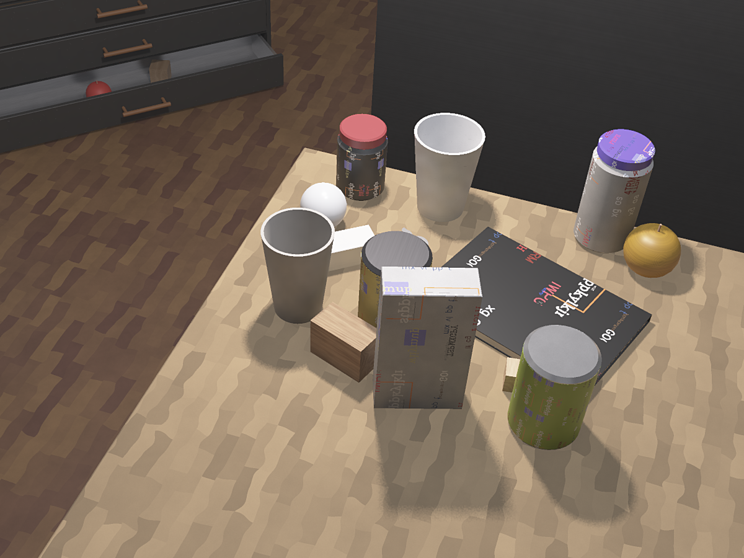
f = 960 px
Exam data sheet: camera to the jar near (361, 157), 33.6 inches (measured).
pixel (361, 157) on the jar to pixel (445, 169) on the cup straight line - 3.1 inches
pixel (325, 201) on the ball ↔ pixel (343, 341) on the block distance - 6.4 inches
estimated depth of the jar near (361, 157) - 33.6 inches
